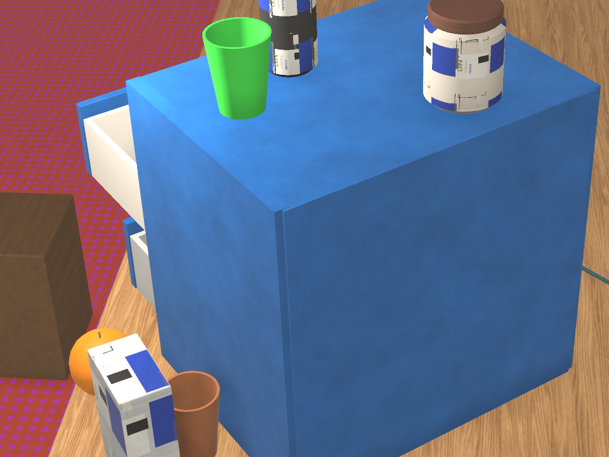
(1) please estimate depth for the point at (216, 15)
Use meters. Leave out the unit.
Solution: 2.41
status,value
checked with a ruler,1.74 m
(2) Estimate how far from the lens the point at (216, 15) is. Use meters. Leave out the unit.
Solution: 1.74
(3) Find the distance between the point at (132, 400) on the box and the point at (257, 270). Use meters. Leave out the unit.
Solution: 0.14
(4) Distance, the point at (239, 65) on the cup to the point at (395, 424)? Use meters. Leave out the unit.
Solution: 0.32
